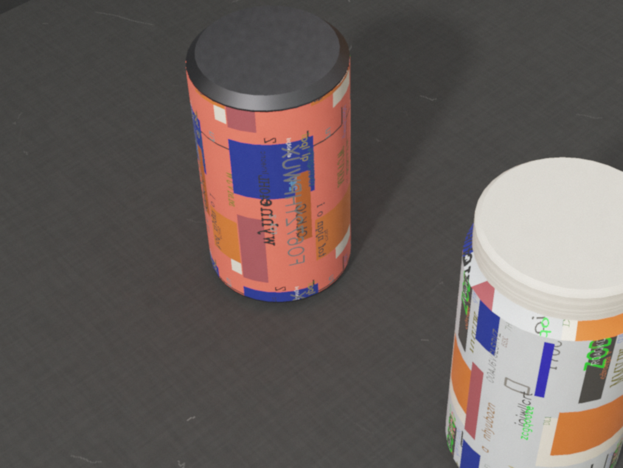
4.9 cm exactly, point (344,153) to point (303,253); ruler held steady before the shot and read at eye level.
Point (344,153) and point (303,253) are 4.9 cm apart.
